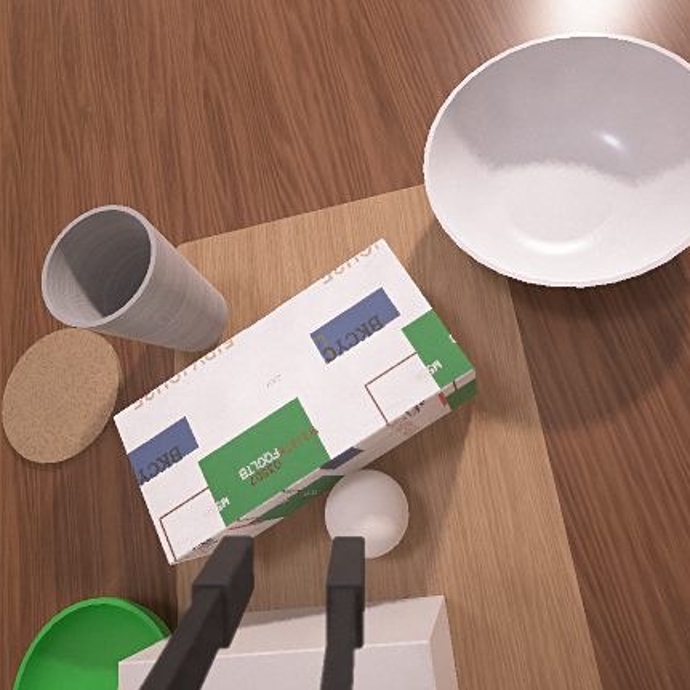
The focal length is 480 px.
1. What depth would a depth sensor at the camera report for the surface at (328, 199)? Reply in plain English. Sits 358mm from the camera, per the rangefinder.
The distance between the lens and the surface at (328, 199) is 358mm.
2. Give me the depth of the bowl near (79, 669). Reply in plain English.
The distance between the lens and the bowl near (79, 669) is 310mm.
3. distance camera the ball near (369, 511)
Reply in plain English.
The camera is separated from the ball near (369, 511) by 247mm.
